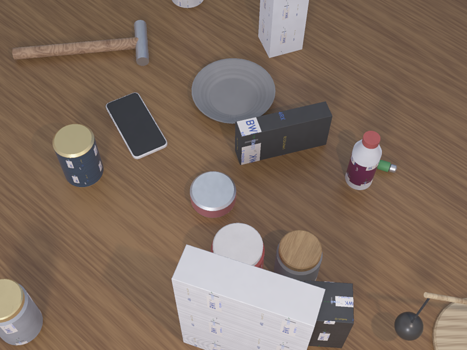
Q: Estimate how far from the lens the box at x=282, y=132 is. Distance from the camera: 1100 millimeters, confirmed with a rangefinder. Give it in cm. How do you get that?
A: Depth ≈ 110.0 cm (given)
There's nothing to calculate: the depth is 110.0 cm.
